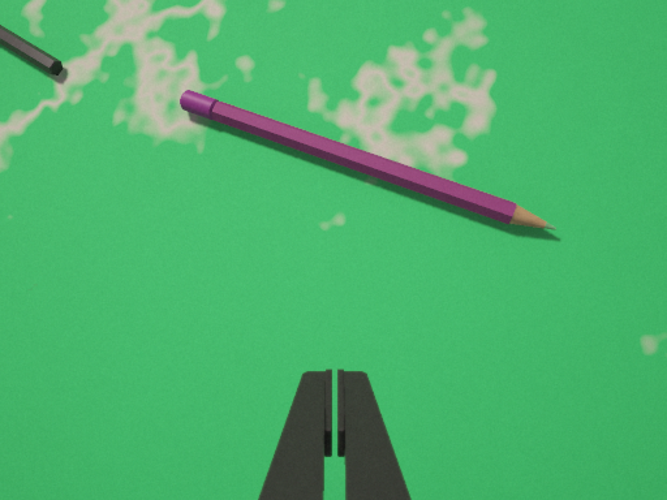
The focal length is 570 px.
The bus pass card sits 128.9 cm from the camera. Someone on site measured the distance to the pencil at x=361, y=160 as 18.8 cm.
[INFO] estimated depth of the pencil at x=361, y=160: 18.8 cm
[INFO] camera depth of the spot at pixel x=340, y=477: 17.7 cm
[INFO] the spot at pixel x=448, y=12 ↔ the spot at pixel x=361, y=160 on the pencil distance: 6.4 cm
